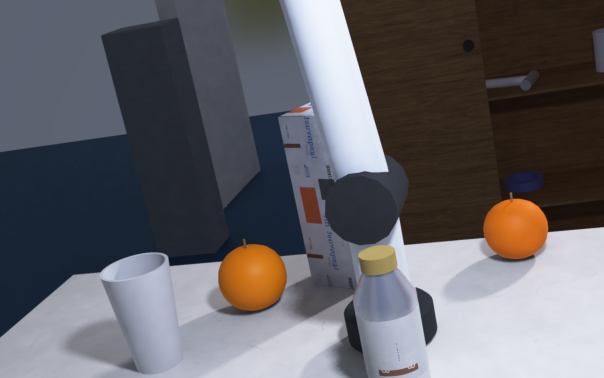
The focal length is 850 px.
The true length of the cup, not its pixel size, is 5 in.
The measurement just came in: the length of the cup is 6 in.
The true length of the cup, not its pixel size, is 6 in.
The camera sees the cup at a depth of 41 in.
